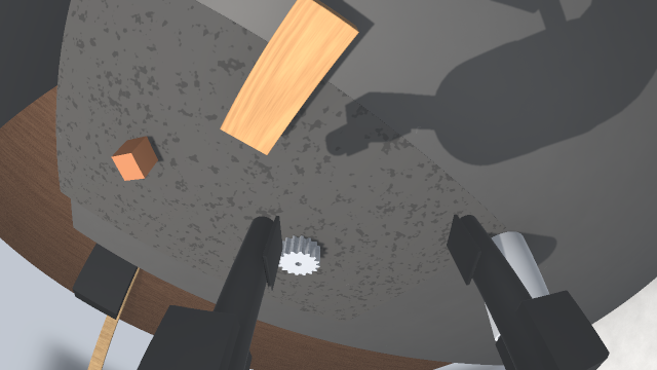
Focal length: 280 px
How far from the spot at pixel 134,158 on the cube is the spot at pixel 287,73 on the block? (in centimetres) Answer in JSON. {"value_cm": 13.4}
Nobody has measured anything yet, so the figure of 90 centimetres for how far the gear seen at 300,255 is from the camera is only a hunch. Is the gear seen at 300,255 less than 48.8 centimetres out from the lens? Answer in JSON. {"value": true}
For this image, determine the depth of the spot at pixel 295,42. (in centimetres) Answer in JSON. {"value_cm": 12.7}
